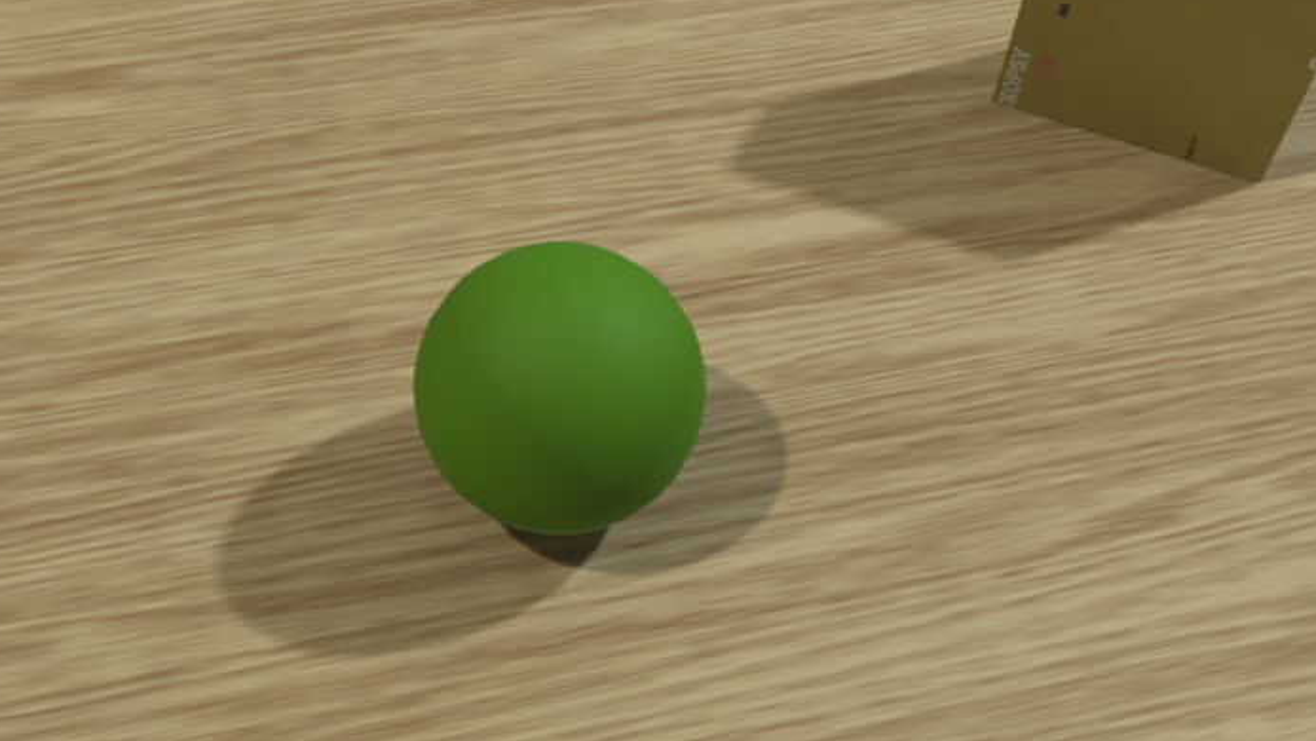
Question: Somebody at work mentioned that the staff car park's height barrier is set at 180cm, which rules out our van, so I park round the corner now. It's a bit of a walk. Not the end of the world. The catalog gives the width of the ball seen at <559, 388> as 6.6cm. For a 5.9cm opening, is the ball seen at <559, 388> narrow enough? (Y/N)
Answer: N

